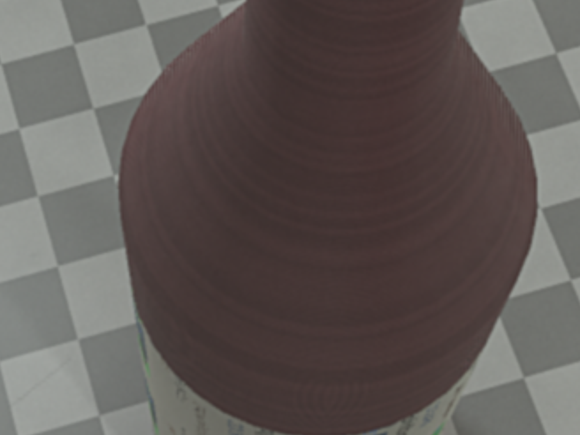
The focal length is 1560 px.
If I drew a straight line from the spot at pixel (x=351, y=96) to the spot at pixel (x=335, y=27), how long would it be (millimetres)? 18 mm
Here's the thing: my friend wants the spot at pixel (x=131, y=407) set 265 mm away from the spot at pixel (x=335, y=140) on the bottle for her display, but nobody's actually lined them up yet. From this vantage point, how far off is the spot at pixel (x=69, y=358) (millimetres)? 463 mm
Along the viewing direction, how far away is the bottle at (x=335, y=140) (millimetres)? 232 mm
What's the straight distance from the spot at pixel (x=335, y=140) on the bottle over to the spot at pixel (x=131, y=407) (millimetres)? 242 mm
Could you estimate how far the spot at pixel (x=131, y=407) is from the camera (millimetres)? 458 mm
